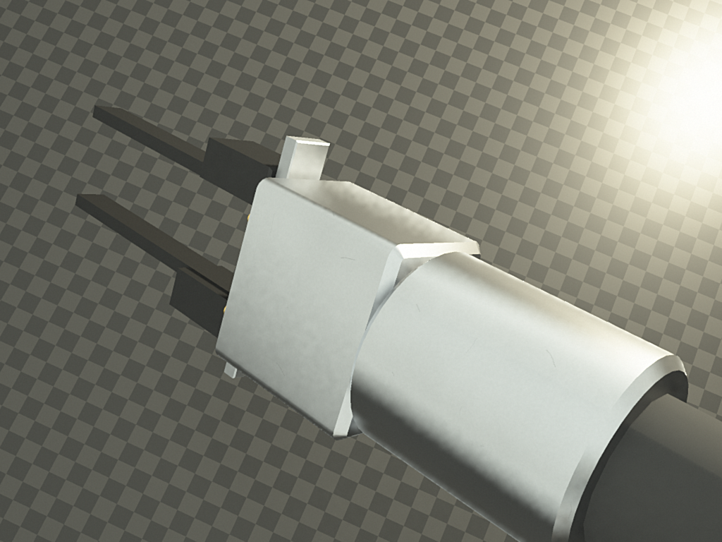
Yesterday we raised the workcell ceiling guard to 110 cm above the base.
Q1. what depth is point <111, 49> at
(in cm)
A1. 64.5 cm

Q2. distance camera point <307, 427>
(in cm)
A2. 56.8 cm

